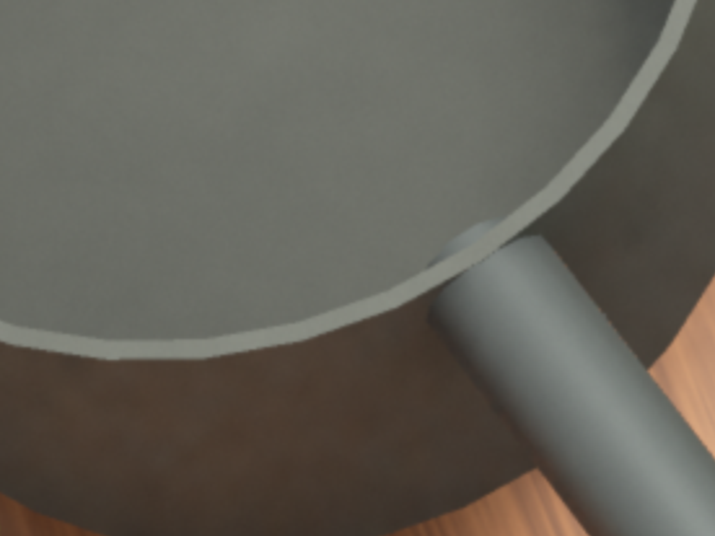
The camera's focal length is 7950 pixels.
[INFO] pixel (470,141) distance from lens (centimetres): 129.2
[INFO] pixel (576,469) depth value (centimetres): 116.8
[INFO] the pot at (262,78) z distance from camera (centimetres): 130.1
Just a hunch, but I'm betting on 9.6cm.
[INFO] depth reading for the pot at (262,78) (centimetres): 130.1
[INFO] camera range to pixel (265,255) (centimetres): 129
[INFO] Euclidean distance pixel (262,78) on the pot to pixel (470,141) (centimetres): 3.6
